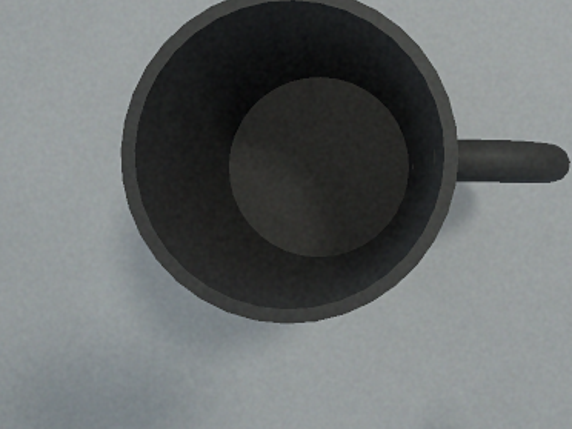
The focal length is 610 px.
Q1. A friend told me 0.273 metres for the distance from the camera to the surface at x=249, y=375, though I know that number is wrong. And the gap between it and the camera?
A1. roughly 0.233 metres

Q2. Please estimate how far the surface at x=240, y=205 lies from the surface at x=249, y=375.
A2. roughly 0.063 metres

